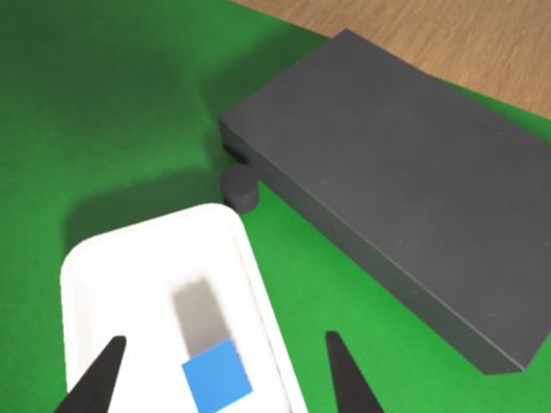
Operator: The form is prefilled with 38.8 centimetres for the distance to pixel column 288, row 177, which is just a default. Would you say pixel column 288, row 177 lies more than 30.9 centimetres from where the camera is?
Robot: no
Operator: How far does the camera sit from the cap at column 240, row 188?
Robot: I'd say 23.9 centimetres.
